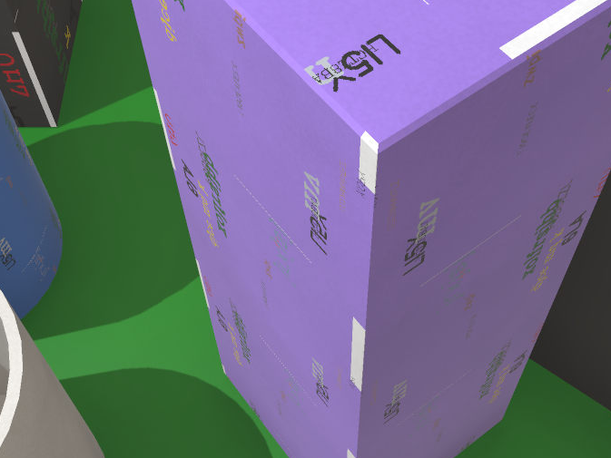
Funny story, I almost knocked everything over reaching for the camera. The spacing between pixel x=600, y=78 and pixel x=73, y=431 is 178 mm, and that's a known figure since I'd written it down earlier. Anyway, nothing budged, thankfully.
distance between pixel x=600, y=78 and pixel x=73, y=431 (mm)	178
